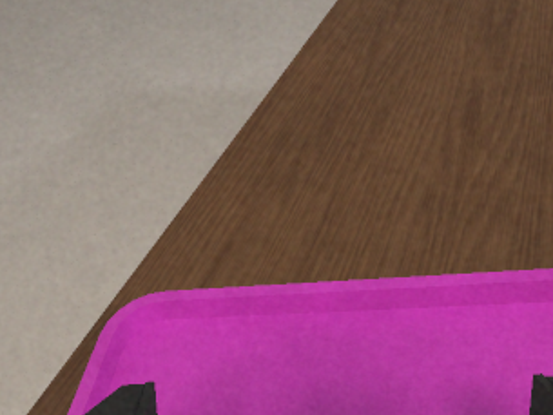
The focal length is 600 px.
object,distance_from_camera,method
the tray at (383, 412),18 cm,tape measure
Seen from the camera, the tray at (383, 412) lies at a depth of 18 cm.
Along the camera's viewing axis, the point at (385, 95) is 34 cm out.
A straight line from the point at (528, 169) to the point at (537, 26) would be 15 cm long.
